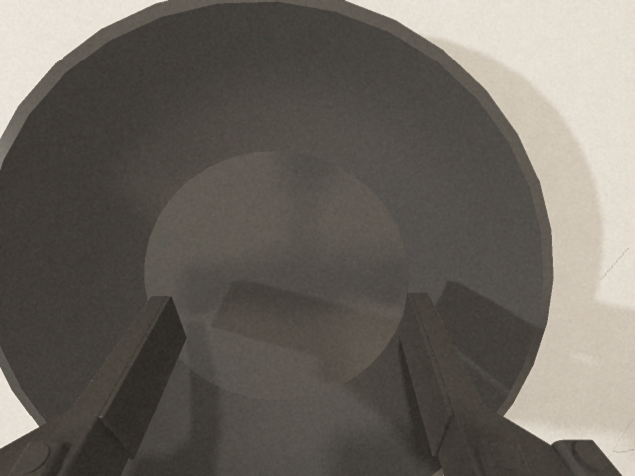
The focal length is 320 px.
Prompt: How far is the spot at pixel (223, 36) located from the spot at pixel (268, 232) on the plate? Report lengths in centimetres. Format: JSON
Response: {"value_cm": 5.8}

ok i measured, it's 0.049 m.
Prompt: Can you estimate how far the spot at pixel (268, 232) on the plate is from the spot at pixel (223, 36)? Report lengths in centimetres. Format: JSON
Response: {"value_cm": 4.9}

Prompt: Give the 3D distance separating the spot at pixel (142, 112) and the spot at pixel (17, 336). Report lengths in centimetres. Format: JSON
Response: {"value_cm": 6.6}

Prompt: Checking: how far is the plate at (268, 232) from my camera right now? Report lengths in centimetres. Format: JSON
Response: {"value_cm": 9.3}

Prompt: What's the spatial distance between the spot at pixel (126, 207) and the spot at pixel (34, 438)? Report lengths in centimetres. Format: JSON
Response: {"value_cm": 5.4}

